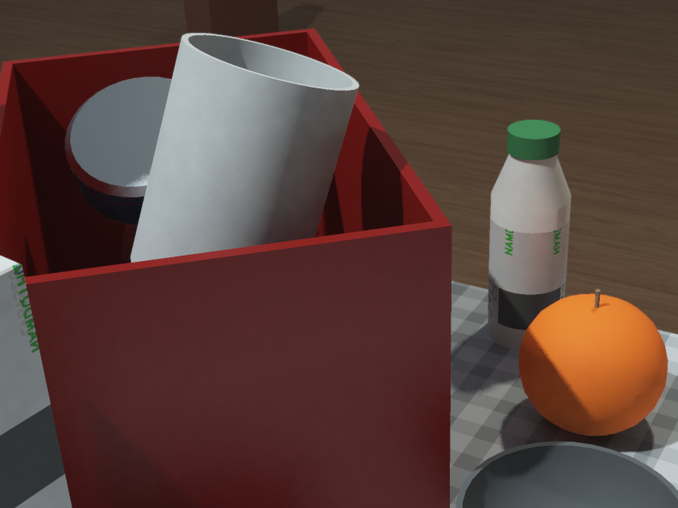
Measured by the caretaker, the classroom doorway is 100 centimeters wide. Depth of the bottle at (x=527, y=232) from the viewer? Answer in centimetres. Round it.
63 centimeters.
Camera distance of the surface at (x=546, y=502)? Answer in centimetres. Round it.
54 centimeters.
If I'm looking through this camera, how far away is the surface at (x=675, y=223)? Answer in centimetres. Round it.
222 centimeters.
